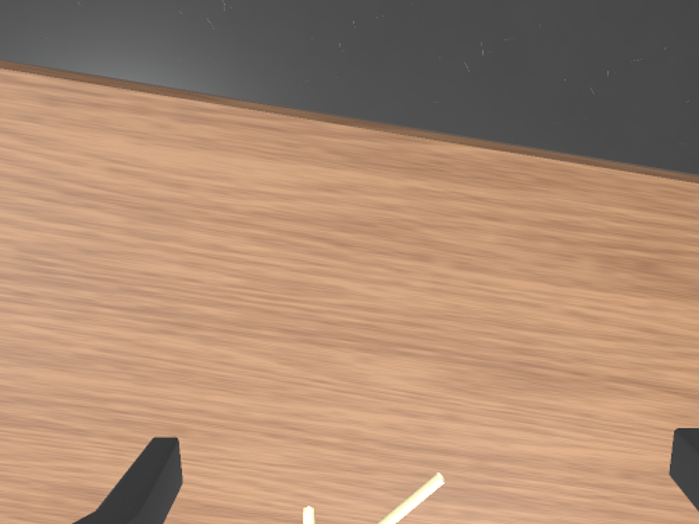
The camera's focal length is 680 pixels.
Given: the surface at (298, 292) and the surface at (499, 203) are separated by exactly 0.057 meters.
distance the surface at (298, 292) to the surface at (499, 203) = 0.057 meters
